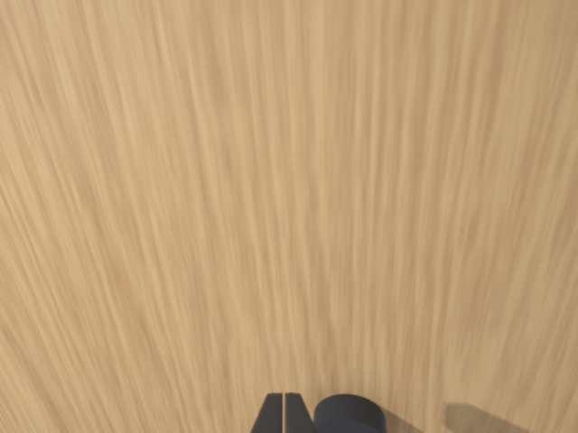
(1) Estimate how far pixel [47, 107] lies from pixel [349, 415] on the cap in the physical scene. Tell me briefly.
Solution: My estimate is 0.144 metres.
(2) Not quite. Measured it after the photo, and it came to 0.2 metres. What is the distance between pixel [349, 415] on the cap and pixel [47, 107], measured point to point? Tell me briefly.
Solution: 0.2 metres
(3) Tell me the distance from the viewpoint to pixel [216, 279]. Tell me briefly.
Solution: That's 0.181 metres.
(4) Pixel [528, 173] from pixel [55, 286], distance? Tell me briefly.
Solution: 0.23 metres
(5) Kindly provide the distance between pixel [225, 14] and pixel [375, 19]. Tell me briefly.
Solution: It comes to 0.052 metres.
